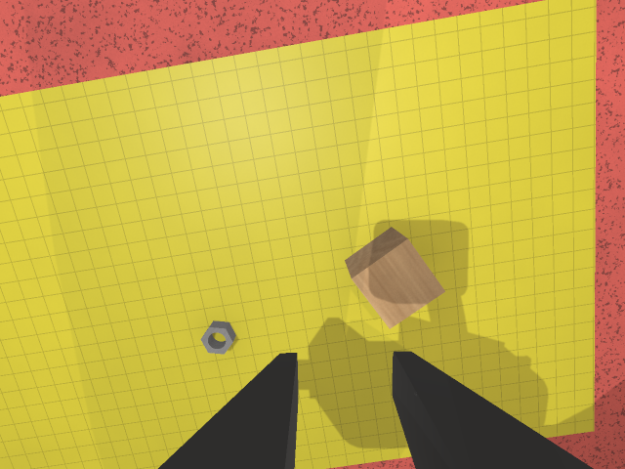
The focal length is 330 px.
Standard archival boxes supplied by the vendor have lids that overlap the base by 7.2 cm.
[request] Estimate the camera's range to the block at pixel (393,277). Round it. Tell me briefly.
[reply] Approximately 16 cm.
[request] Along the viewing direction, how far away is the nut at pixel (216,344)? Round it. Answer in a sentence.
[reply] The nut at pixel (216,344) sits about 19 cm away.
